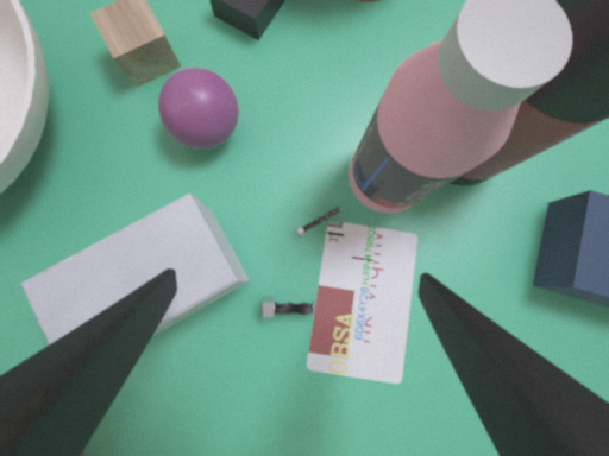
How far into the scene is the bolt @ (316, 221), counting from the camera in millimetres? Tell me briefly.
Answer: Seen from the camera, the bolt @ (316, 221) lies at a depth of 211 millimetres.
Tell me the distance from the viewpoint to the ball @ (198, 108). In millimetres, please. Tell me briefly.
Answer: The range from the camera to the ball @ (198, 108) is 181 millimetres.
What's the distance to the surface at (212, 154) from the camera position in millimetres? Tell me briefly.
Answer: Relative to the camera, the surface at (212, 154) sits at a depth of 219 millimetres.
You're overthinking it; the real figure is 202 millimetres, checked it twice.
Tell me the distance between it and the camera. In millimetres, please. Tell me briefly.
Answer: The distance from the camera to the surface at (212, 154) is 202 millimetres.
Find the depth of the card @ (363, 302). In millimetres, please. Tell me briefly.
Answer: Measured from the camera, the card @ (363, 302) is 192 millimetres away.
